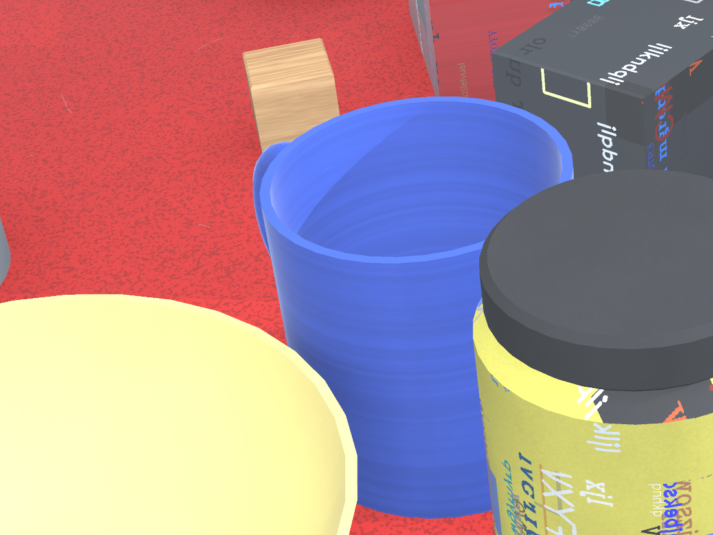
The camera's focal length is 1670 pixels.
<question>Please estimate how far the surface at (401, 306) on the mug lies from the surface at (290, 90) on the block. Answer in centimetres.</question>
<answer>Approx. 23.1 centimeters</answer>
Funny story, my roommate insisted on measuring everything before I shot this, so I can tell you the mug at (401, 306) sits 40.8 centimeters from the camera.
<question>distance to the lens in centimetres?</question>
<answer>40.8 centimeters</answer>
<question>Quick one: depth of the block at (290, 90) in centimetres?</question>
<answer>Approx. 60.2 centimeters</answer>
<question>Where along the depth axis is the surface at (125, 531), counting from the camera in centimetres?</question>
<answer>Approx. 45.1 centimeters</answer>
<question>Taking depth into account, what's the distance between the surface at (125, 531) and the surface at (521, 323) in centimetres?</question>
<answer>Approx. 16.7 centimeters</answer>
